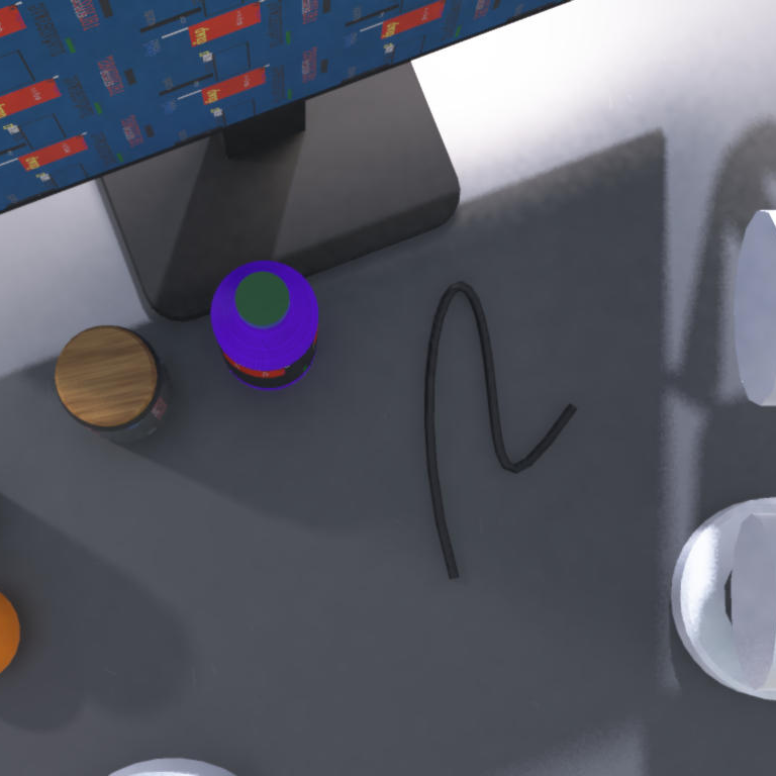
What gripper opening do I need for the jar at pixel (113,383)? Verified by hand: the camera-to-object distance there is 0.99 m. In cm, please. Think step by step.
Distance = 99.0 cm (your figure)
Endpoints: (85, 426), (144, 338)
Apparent span = √((144 − 85)² + (426 − 338)²) = 106 px
Focal length ≈ 1690 px
Real span = distance × apparent span / focal length = 99.0 × 106 / 1690 = 6.2 cm
